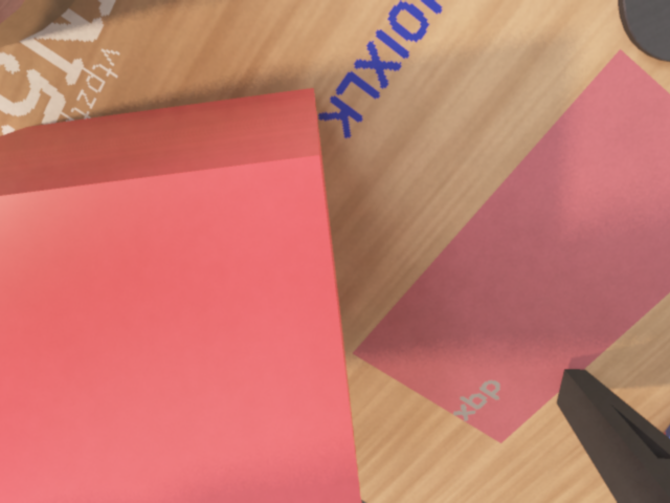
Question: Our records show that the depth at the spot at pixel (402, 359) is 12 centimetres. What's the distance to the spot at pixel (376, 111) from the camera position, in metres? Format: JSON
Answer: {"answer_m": 0.097}

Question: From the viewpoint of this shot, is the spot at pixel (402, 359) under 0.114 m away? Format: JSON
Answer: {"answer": false}

